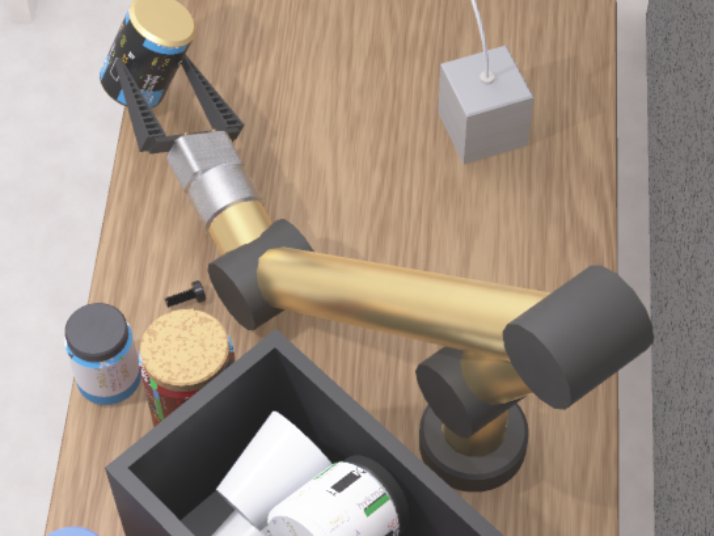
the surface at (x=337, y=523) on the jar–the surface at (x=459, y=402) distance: 0.16 metres
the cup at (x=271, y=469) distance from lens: 1.49 metres
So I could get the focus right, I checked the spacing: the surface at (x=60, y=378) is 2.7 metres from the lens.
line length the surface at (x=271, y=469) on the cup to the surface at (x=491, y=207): 0.47 metres
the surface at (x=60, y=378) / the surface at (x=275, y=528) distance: 1.27 metres
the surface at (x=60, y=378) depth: 2.7 metres
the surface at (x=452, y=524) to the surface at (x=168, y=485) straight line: 0.28 metres
